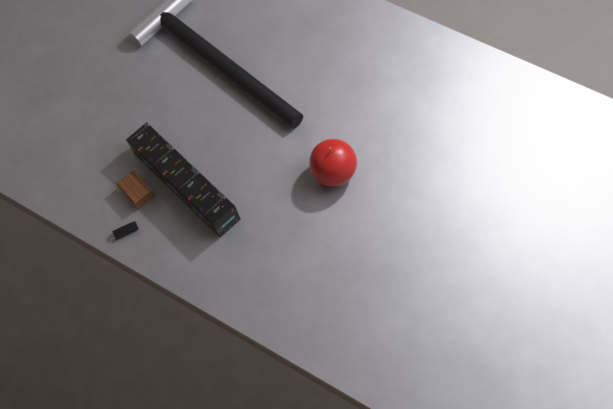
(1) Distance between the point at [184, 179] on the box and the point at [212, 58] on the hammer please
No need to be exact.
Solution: Approx. 0.2 m.
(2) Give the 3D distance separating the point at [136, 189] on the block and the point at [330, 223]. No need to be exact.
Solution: Approx. 0.3 m.
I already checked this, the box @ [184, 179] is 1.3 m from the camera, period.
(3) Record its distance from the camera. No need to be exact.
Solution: 1.3 m.
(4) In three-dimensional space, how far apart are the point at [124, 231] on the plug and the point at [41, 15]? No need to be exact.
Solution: Approx. 0.4 m.
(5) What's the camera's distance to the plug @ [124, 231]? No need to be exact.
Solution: Approx. 1.3 m.
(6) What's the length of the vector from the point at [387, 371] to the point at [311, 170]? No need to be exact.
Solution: Approx. 0.3 m.
